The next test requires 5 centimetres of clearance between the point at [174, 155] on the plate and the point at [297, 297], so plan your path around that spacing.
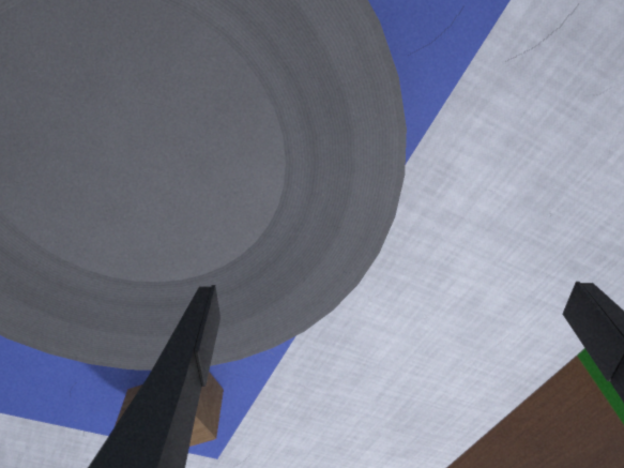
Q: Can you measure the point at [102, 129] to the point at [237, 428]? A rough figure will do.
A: 24 centimetres.
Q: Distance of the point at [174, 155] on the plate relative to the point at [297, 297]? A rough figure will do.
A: 10 centimetres.
